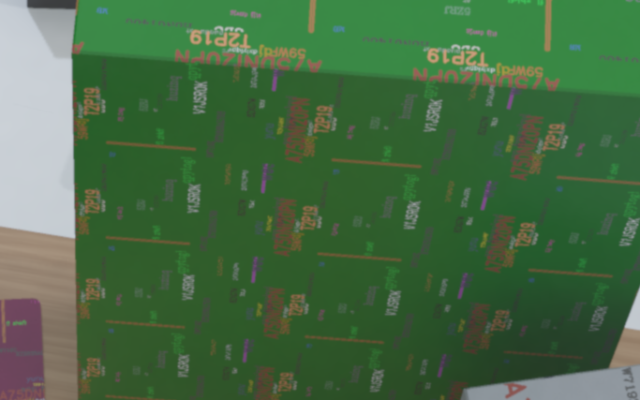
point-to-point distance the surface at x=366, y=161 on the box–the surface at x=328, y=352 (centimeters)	15.6
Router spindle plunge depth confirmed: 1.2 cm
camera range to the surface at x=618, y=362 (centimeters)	120.4
